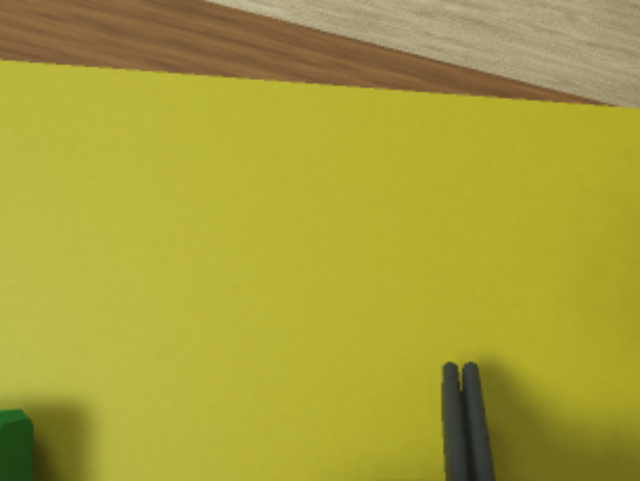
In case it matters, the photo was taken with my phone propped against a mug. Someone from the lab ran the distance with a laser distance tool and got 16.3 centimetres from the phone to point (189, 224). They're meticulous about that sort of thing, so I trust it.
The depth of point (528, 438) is 15.6 centimetres.
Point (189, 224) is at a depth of 16.3 centimetres.
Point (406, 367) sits 15.8 centimetres from the camera.
